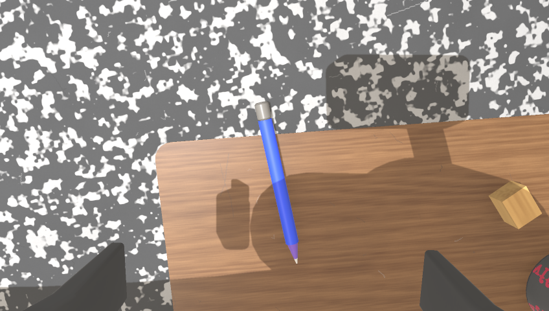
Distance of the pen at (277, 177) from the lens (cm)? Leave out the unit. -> 23.4
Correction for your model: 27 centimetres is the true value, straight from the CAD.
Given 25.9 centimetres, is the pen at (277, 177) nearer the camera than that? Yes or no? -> no
